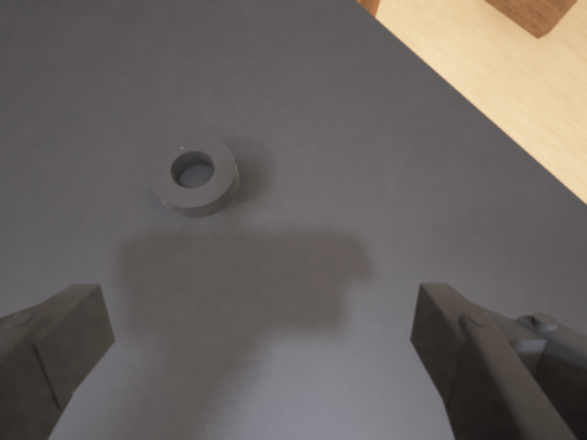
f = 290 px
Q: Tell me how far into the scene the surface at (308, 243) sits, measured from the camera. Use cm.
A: Around 21.3 centimetres
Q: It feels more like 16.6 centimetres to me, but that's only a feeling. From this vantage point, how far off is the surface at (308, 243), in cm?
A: Around 21.3 centimetres
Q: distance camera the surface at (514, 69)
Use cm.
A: Around 164.8 centimetres
